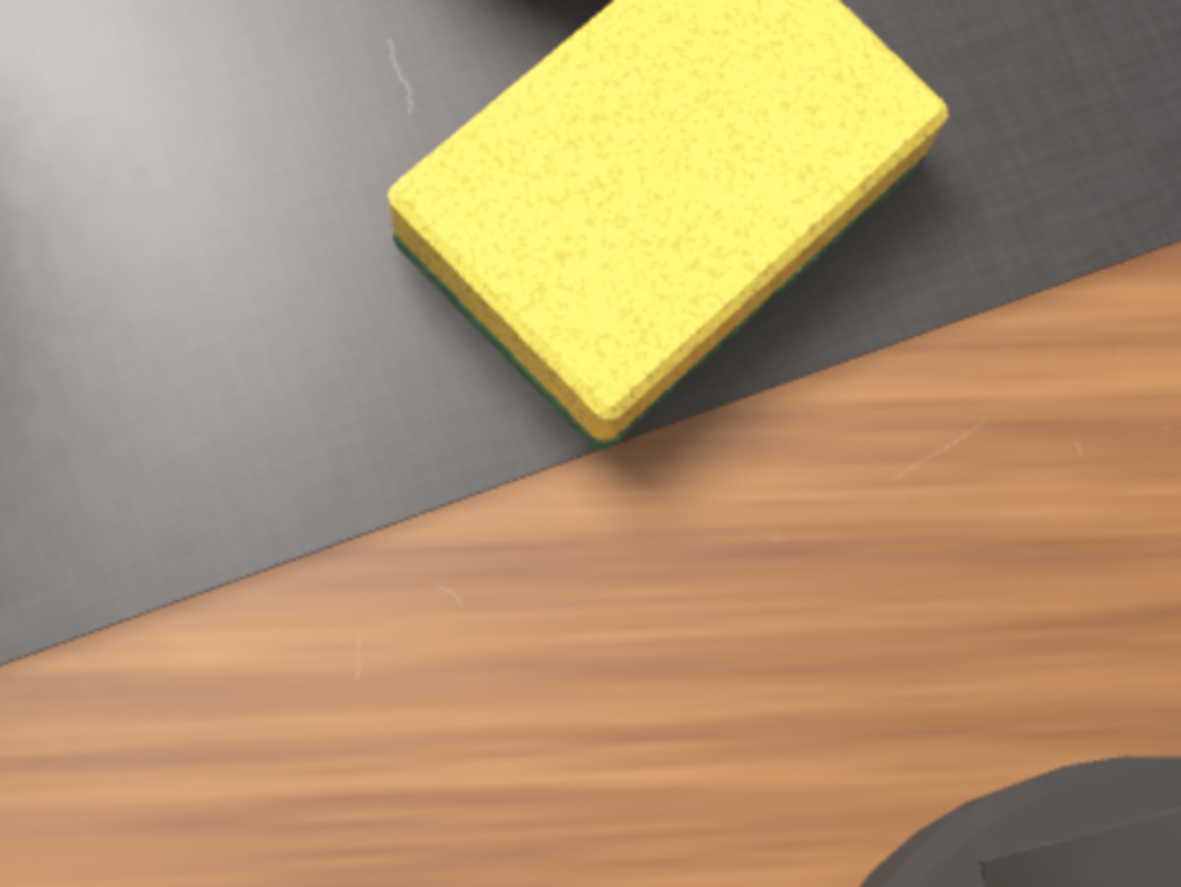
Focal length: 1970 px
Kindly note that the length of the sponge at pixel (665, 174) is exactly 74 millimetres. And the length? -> 74 millimetres
